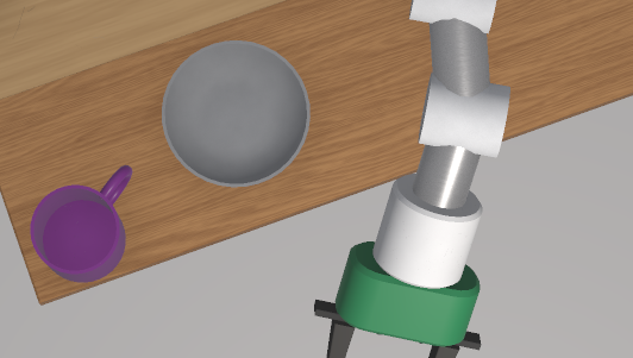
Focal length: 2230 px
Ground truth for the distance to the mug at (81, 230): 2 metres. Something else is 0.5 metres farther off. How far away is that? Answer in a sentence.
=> It works out to 2.5 metres.
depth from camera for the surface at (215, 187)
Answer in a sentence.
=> That's 2.01 metres.
